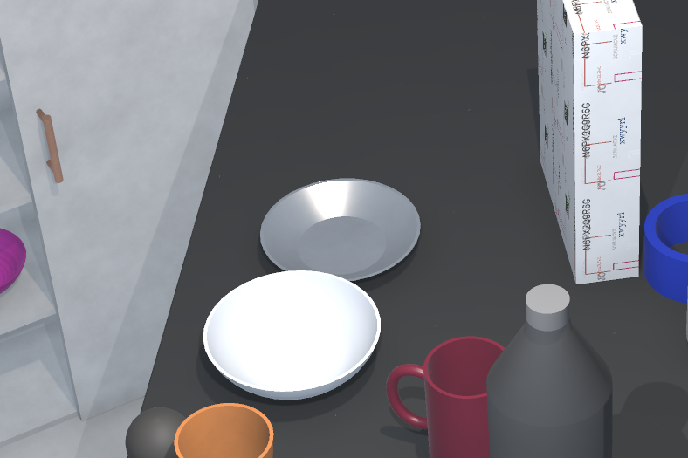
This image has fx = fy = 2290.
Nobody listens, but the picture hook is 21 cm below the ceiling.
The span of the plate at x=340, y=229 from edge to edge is 14 cm.
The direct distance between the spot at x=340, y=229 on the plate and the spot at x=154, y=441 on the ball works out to 34 cm.
